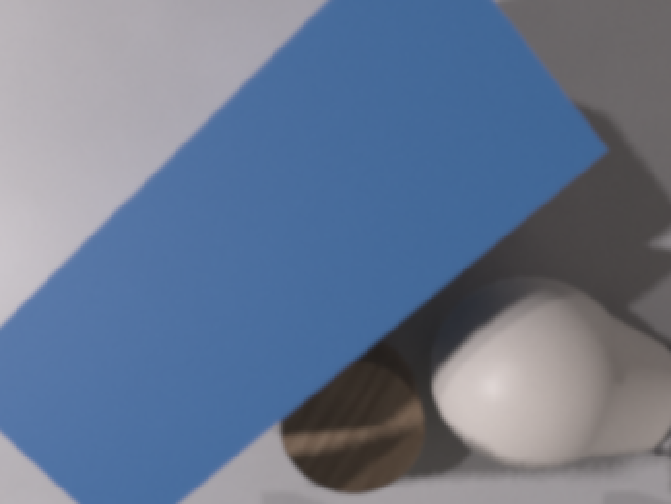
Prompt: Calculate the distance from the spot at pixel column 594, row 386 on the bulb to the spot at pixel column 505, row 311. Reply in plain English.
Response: 2.2cm or so.

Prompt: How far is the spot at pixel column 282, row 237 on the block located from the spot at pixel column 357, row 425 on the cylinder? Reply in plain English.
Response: Looks like 6.4cm.

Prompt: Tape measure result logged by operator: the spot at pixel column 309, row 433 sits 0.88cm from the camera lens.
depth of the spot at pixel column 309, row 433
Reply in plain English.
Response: 0.88cm can't be right. It looks like about 12.9cm.

